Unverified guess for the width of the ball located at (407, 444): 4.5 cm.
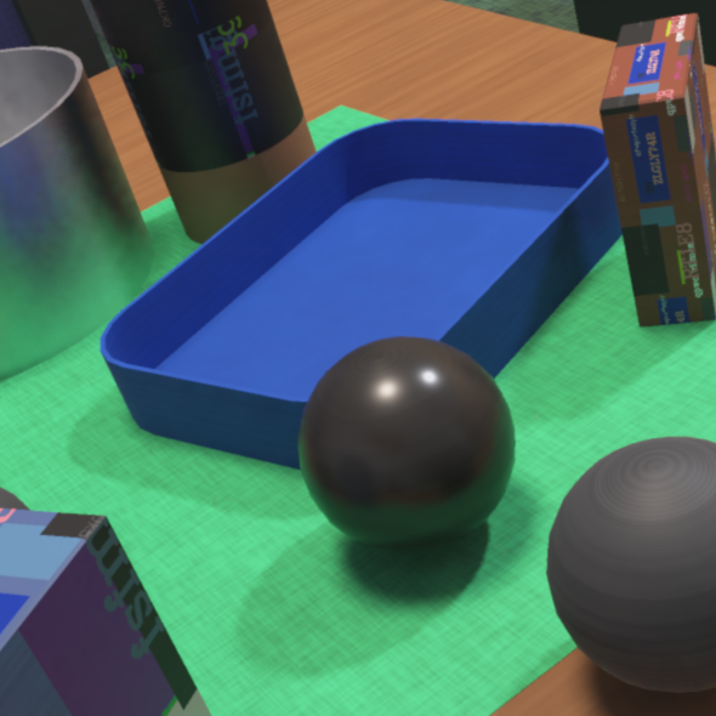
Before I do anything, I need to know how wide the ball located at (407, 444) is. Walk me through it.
Distance: about 39.9 cm
Opposite edges: (297, 445), (515, 445)
Size in pixels = 515 - 297 = 218 px
Focal length: about 1320 px
Actual size = distance * size in pixels / focal length = 39.9 * 218 / 1320 = 6.6 cm
